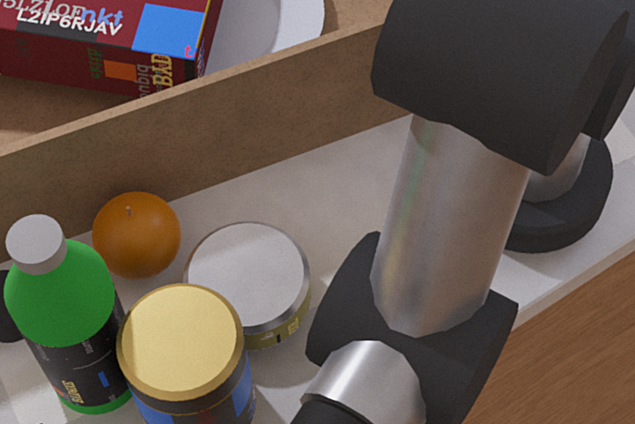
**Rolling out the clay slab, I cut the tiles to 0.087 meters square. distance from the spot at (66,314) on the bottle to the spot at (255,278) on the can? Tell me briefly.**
Approximately 0.16 meters.

